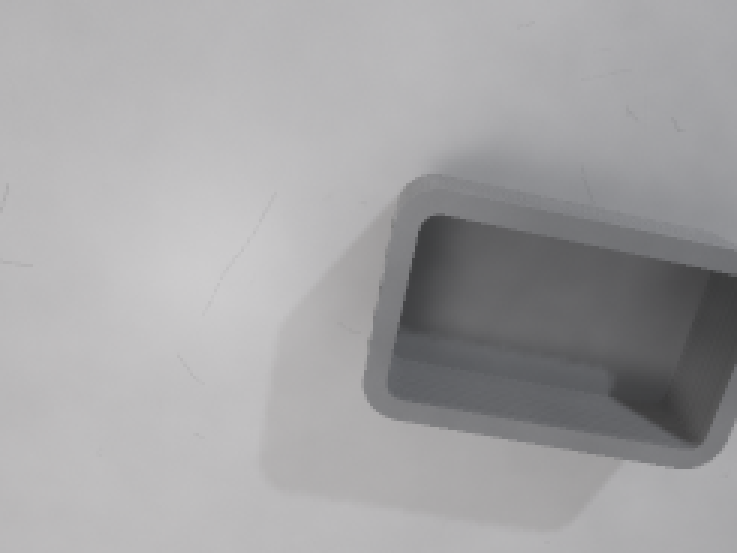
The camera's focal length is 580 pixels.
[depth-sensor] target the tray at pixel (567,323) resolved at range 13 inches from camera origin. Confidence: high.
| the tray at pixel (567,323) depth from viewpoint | 13 inches |
